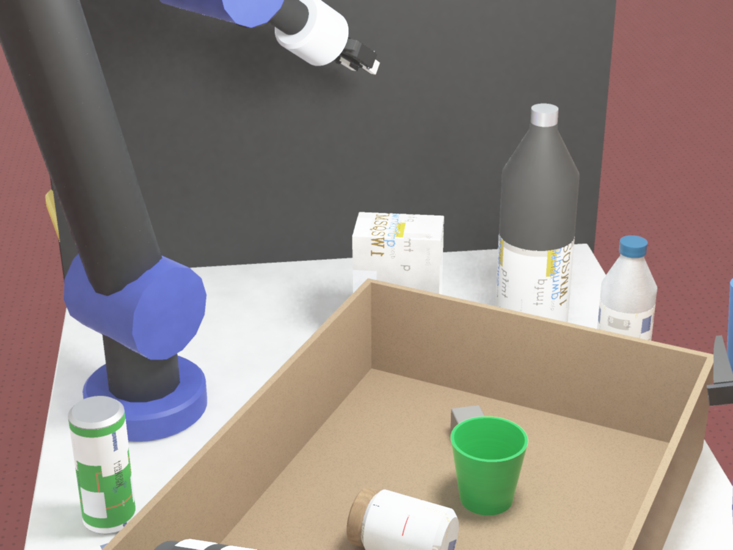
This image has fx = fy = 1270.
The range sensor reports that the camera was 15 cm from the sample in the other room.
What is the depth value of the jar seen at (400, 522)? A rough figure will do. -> Roughly 119 cm
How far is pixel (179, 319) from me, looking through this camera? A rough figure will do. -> Roughly 137 cm
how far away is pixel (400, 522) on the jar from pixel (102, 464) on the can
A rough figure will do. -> Roughly 29 cm
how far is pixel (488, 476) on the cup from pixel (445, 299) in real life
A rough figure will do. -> Roughly 25 cm
